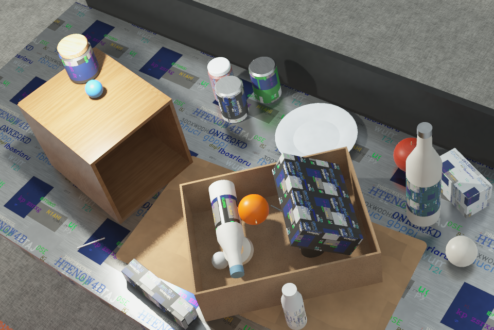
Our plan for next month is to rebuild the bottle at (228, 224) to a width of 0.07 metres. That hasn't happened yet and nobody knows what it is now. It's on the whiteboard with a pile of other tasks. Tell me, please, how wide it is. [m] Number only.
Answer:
0.06
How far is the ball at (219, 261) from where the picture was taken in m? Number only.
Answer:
1.78
